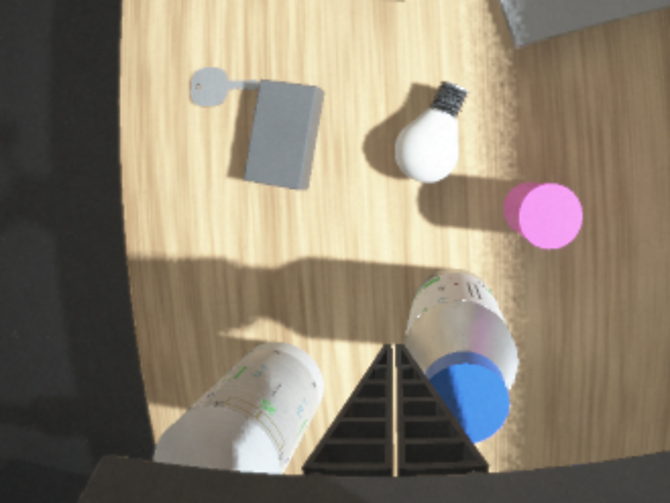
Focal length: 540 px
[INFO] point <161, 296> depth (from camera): 13.1 in
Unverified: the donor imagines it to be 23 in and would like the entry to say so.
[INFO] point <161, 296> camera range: 13.1 in
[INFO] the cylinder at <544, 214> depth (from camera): 8.9 in
